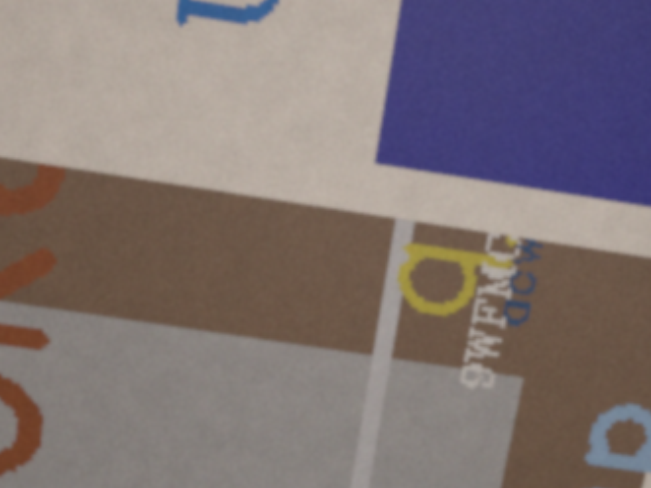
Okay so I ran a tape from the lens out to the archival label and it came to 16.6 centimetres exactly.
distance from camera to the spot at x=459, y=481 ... 2.4 centimetres
